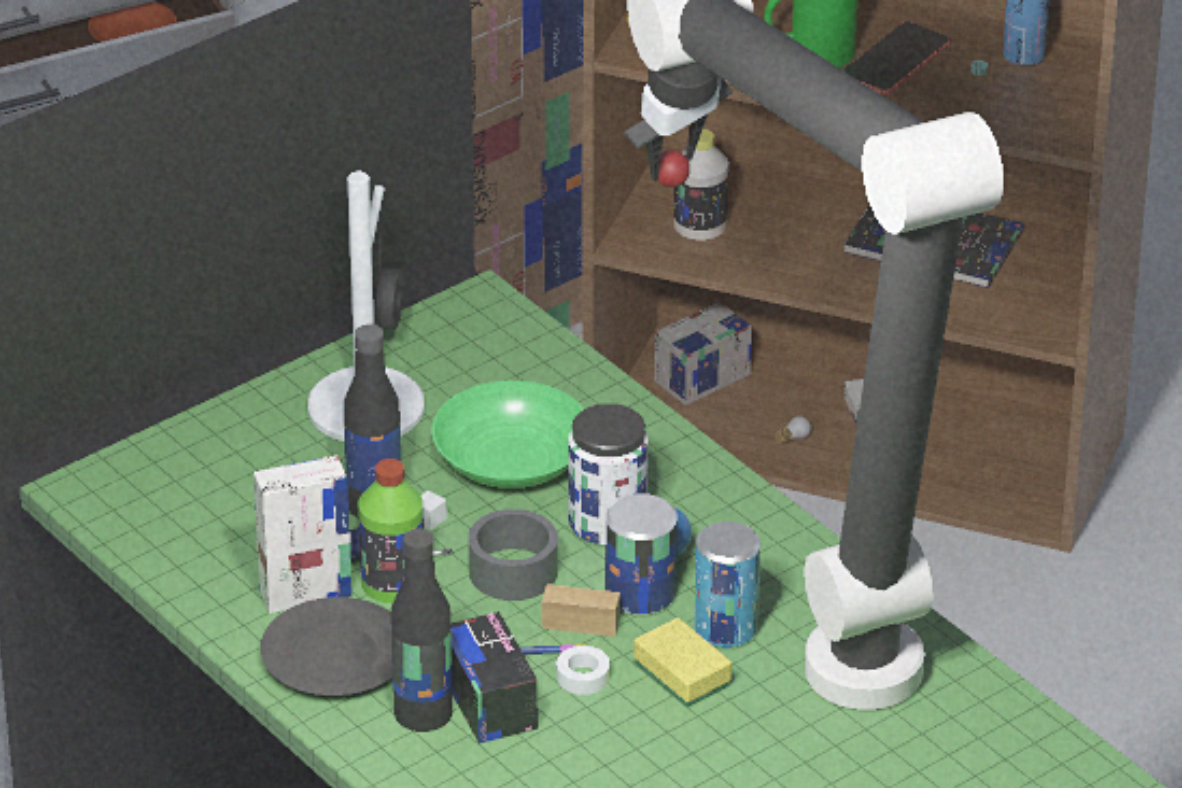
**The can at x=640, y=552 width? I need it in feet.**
0.2

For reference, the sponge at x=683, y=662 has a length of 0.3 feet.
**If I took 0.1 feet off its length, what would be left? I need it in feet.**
0.2

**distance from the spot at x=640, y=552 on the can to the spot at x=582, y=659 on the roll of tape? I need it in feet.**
0.4

